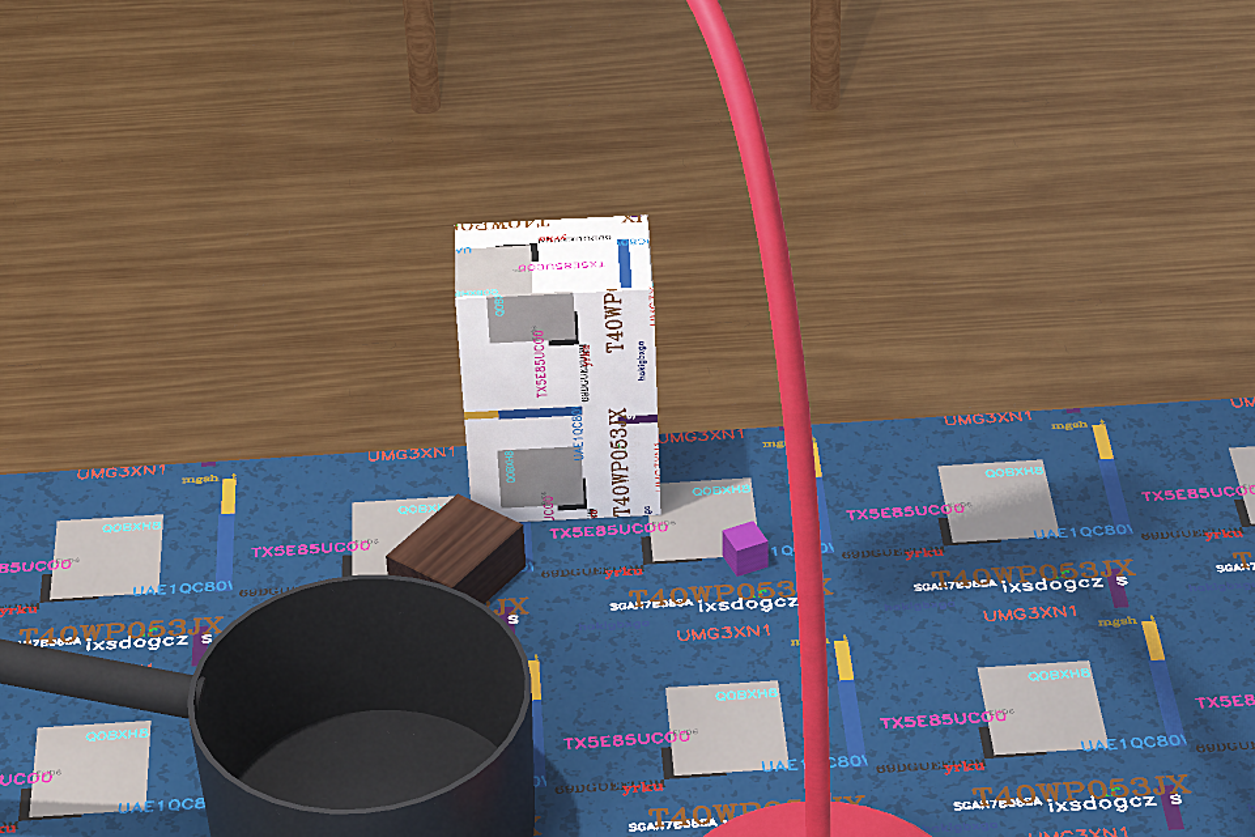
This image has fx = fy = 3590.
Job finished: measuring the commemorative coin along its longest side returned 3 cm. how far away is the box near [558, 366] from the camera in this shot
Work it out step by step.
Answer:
Actual size ≈ 17.3 cm
Endpoints: (550, 219), (565, 519)
Size in pixels = sqrt((565 - 550)^2 + (519 - 219)^2) = 300 px
Distance from the camera = focal length * actual size / size in pixels = 3590 * 17.3 / 300 = 207.0 cm
